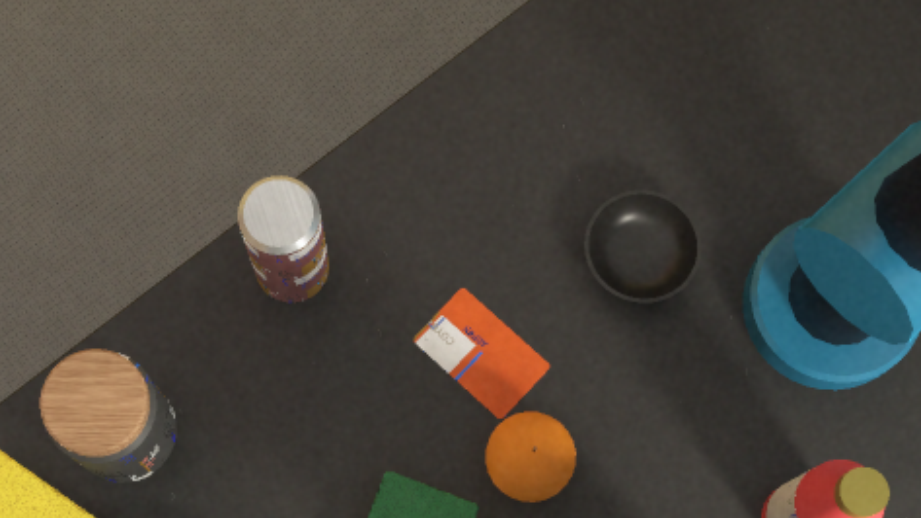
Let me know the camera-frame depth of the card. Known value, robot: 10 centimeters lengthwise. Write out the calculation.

Real size = 10.0 cm (your figure)
Opposite edges: (438, 313), (524, 392)
Size in the image = sqrt((524 - 438)**2 + (392 - 313)**2) = 117 px
Focal length ~ 1570 px
Distance = focal length * real size / size in the image = 1570 * 10.0 / 117 = 134.2 cm
